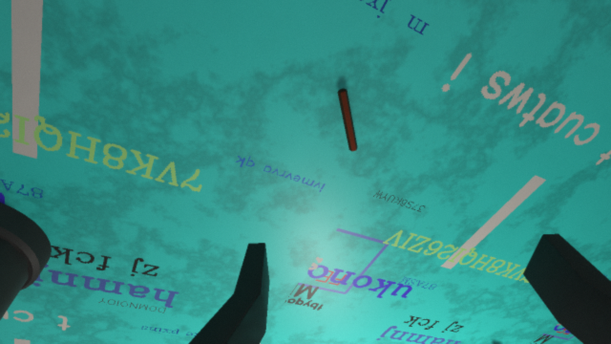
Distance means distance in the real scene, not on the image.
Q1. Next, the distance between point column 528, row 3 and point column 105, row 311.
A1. 41 centimeters.

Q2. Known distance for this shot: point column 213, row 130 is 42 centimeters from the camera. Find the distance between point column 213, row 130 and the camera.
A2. 42 centimeters.

